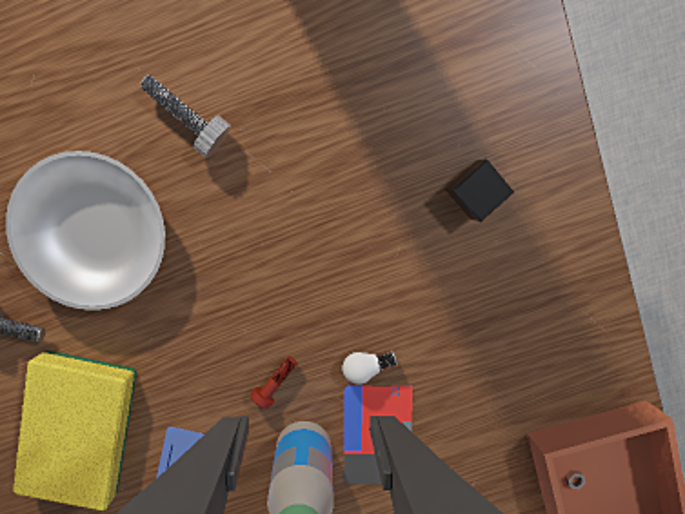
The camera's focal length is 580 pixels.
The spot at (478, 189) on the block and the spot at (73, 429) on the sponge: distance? It comes to 34.4 centimetres.
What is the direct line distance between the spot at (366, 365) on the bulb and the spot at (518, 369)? Estimated: 12.5 centimetres.
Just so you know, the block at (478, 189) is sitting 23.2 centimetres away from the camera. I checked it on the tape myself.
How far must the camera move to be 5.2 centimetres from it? That comes to 18 centimetres.
